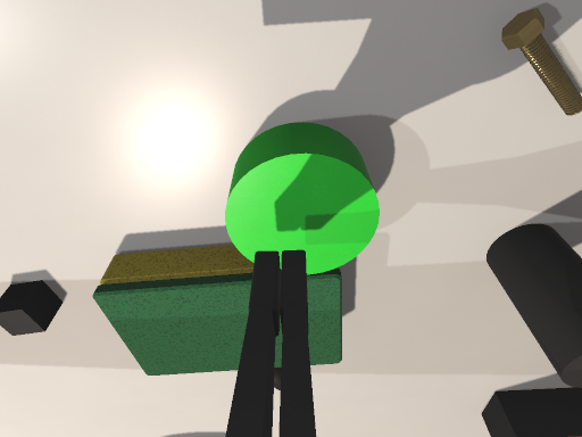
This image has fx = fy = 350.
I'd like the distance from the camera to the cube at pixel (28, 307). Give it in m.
0.158 m
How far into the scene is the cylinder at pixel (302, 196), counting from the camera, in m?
0.112 m
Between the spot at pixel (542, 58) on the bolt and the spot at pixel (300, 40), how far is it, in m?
0.071 m
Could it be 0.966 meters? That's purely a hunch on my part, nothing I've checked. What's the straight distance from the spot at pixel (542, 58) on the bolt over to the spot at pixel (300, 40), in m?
0.071 m
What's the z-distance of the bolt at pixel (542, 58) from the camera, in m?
0.102 m
